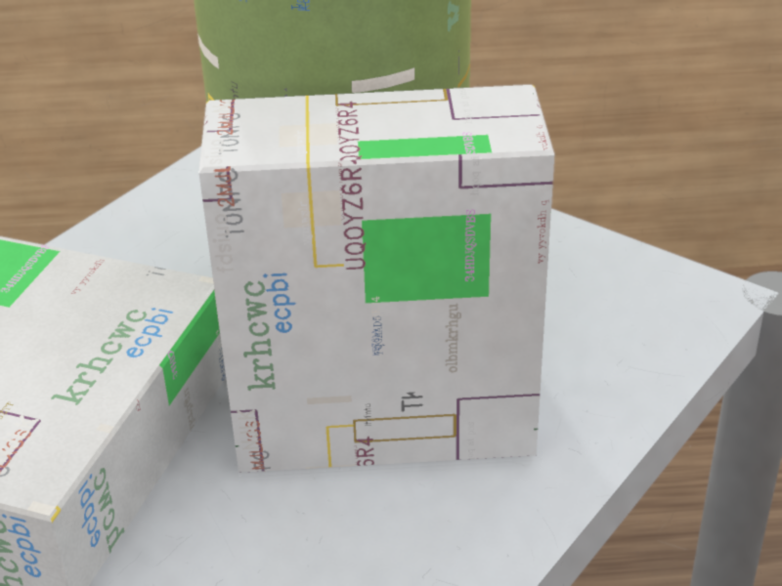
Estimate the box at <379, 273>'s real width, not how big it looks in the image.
about 2.8 inches
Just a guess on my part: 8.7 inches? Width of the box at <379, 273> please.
about 2.8 inches
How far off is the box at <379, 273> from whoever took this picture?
about 10.9 inches
